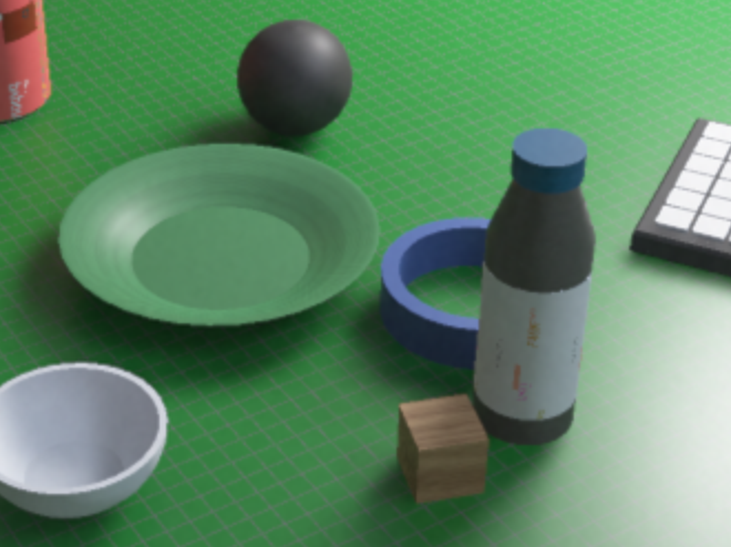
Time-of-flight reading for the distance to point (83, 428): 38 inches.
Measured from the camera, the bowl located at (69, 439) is 37.9 inches away.
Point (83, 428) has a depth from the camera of 38 inches.
